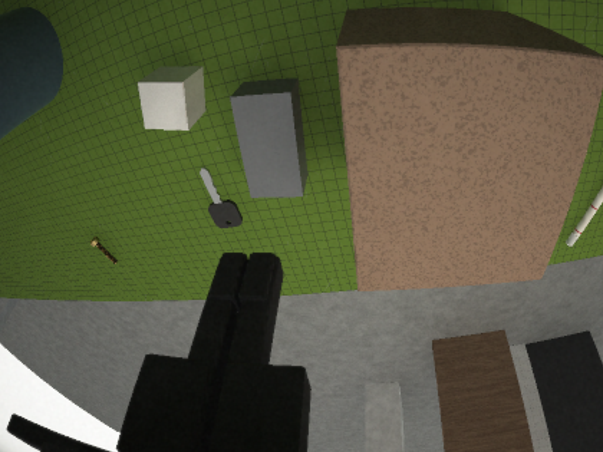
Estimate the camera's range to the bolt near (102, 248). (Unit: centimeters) 30.6 cm
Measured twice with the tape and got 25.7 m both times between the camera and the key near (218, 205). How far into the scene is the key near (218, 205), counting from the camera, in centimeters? 25.7 m can't be right. It looks like about 25.7 cm.
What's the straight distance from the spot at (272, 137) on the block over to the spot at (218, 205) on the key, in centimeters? 8.5 cm
